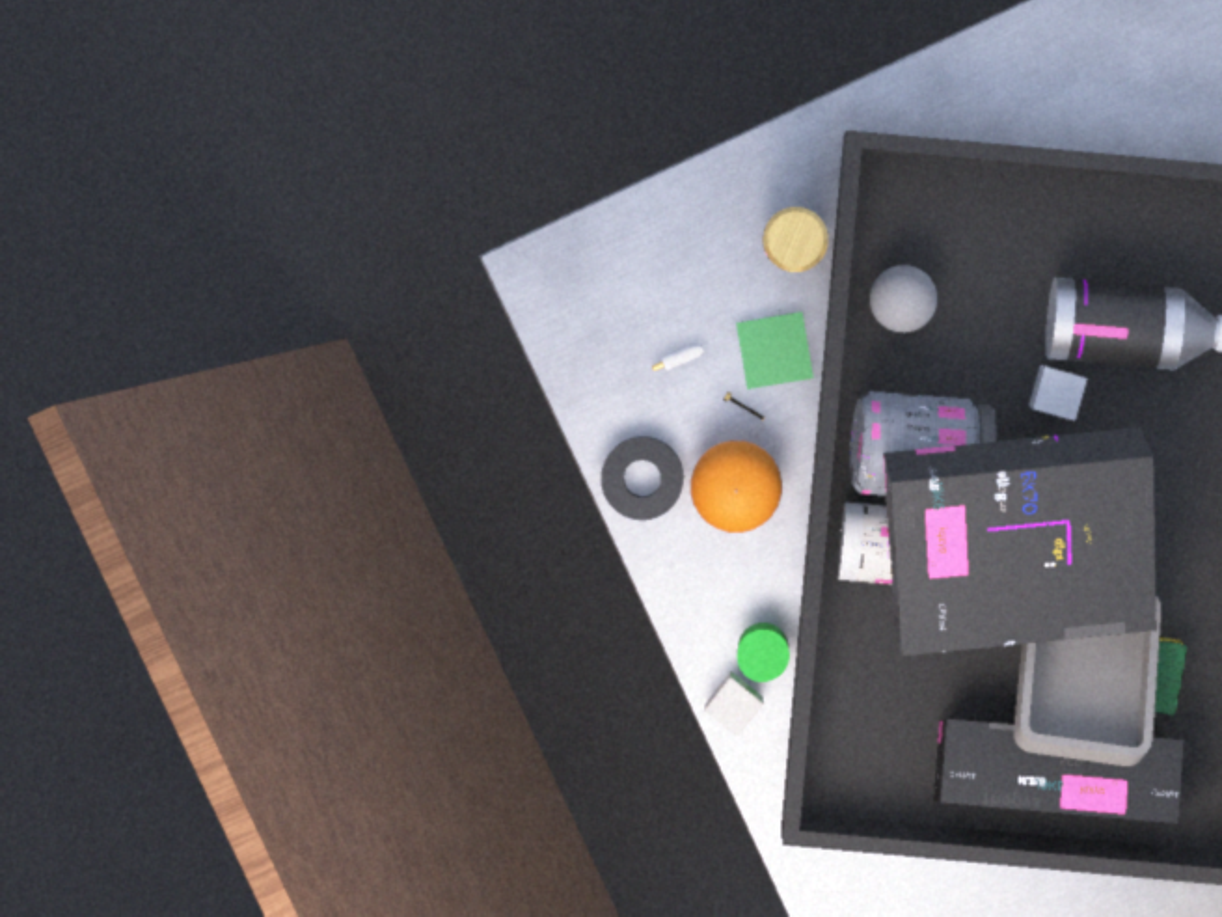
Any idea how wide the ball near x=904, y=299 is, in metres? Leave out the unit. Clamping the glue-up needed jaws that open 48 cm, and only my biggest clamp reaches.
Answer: 0.05
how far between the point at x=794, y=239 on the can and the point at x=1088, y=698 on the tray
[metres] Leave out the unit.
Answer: 0.46
